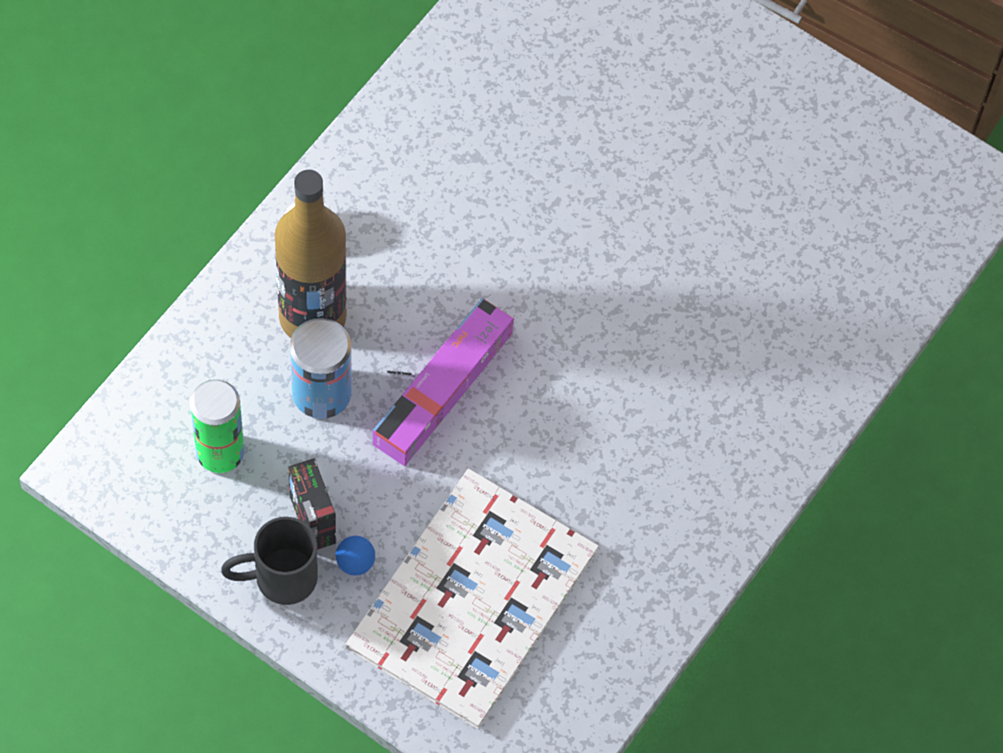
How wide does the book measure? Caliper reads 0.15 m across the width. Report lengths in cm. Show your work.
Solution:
Actual size ≈ 15.0 cm, as given
So the width is 15.0 cm.
